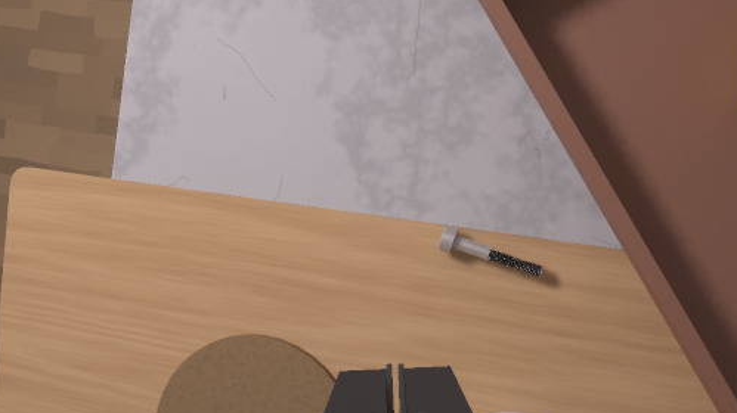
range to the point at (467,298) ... 11.5 inches.
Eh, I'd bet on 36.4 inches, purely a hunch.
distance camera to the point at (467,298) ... 11.5 inches.
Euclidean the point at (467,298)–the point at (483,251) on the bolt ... 1 inch.
